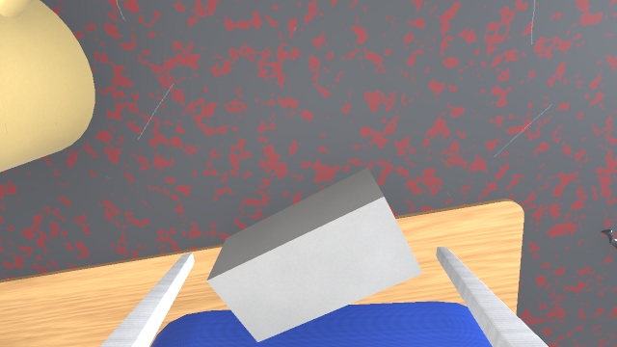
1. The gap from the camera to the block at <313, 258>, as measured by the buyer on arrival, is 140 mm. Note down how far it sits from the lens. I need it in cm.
The depth is 14 cm.
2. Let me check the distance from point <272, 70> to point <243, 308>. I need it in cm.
Straight line: 12.2 cm.
